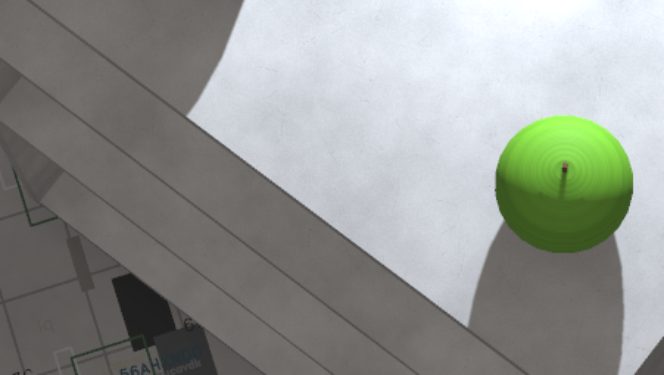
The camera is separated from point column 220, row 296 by 2.47 meters.
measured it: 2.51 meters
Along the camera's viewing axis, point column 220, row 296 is 2.51 meters out.
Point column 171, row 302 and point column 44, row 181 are 0.11 meters apart.
